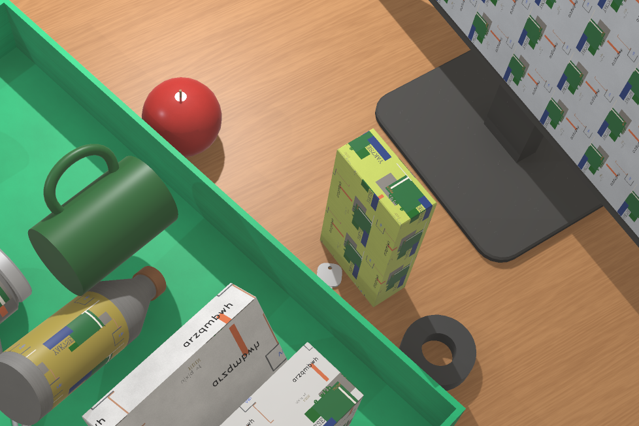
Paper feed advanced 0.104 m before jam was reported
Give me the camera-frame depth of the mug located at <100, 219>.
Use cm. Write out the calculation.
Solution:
Real size ≈ 12.4 cm
Opposite edges: (37, 254), (148, 165)
Apparent size = √((148 - 37)² + (254 - 165)²) = 142 px
Focal length ≈ 1060 px
Depth = focal length × real size / apparent size = 1060 × 12.4 / 142 = 92.6 cm
